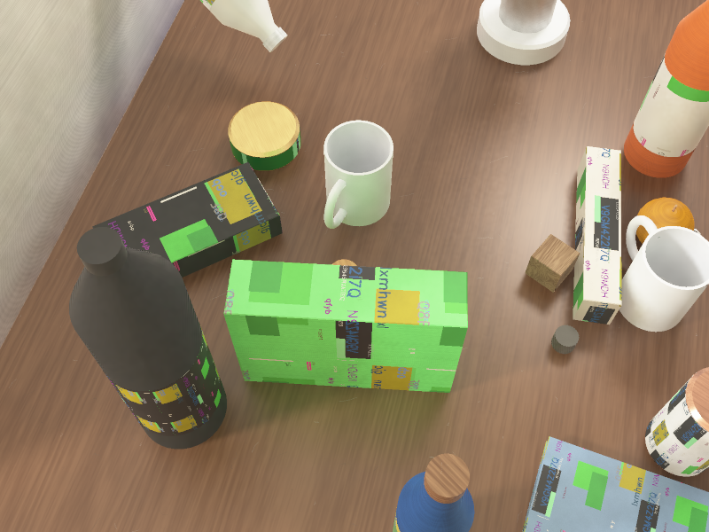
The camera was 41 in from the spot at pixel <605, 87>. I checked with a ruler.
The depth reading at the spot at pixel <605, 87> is 41 in.
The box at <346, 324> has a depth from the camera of 28 in.
